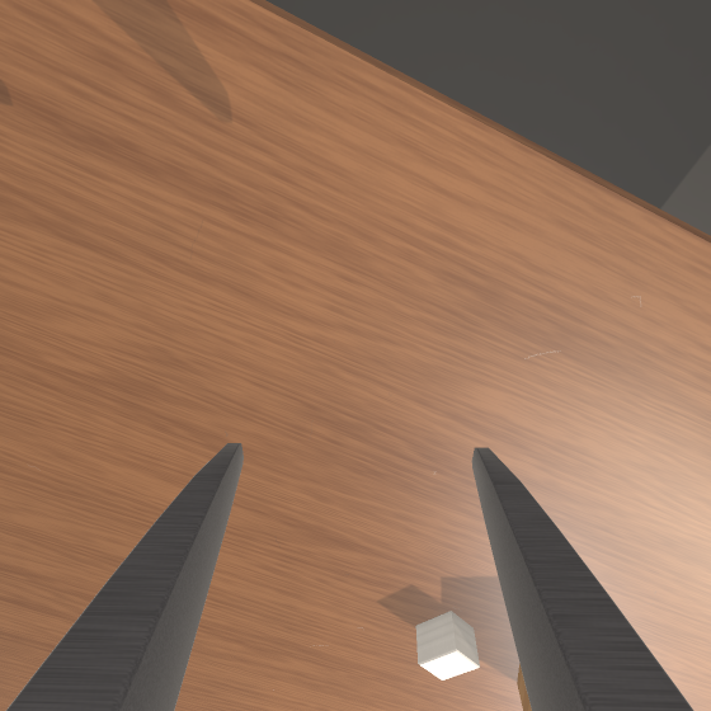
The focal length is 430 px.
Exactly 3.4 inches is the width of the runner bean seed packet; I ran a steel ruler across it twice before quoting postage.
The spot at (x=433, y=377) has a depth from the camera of 7.1 inches.
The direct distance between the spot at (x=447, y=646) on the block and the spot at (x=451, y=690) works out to 3.8 inches.
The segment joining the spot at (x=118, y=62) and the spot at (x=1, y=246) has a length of 3.4 inches.
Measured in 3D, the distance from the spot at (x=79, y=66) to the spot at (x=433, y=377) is 6.4 inches.
